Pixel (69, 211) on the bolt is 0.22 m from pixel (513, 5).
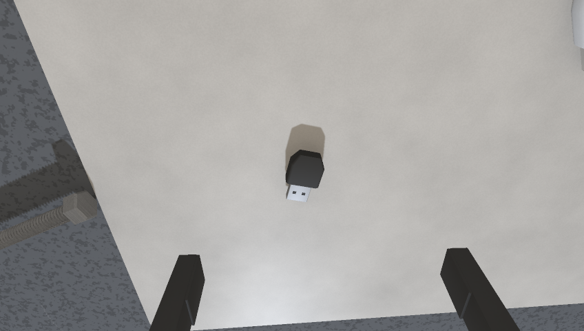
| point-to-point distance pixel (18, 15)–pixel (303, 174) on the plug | 0.13 m. |
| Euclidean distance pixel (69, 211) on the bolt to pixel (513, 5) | 0.22 m. |
